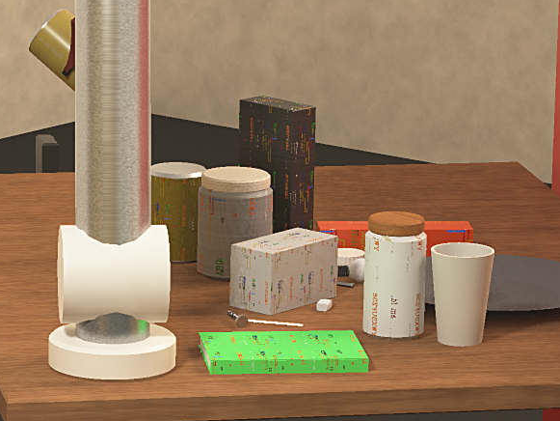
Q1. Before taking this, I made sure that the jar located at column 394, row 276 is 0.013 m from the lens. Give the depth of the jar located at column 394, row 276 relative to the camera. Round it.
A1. Roughly 4.2 m. The 0.013 m figure must have the wrong number or unit.

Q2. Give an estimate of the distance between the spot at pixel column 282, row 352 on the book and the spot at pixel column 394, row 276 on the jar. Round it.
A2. 0.2 m.

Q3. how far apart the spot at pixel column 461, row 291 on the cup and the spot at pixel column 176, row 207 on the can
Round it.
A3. 0.5 m.

